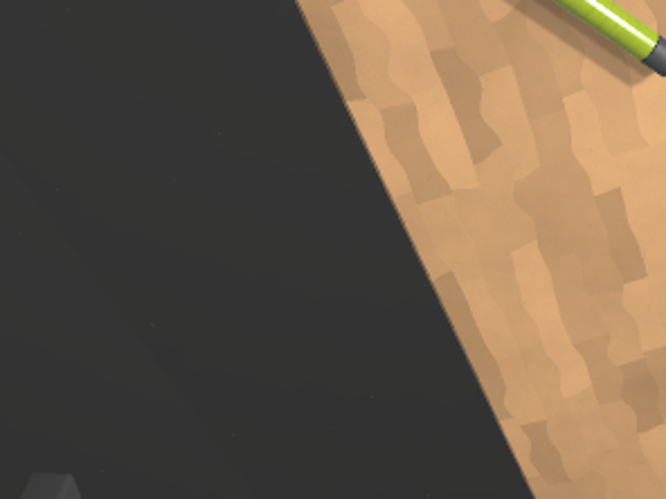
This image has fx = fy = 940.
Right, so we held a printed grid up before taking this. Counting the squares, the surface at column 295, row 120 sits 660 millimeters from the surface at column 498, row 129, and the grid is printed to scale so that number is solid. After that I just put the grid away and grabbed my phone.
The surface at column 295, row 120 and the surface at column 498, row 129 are 660 millimeters apart.
